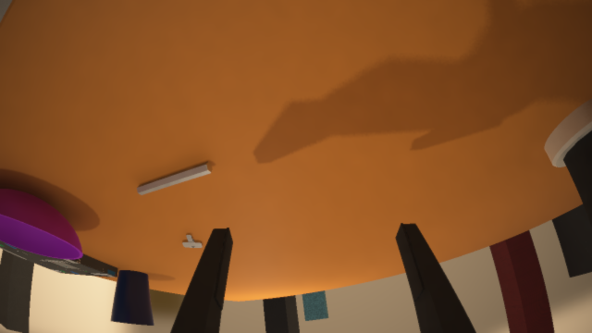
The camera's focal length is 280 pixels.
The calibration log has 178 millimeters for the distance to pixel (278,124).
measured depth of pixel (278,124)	178 millimeters
